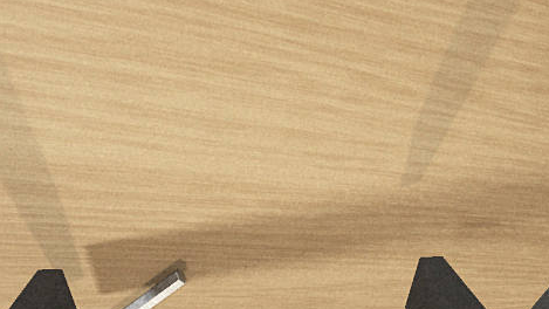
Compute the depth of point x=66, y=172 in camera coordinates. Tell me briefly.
103 millimeters, roughly.
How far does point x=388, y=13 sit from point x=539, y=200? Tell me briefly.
Roughly 113 millimeters.
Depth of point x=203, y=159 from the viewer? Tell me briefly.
Around 113 millimeters.
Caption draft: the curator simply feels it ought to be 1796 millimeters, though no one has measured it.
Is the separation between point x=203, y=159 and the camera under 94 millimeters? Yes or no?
no
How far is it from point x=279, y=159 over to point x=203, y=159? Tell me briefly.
Estimated: 24 millimeters.
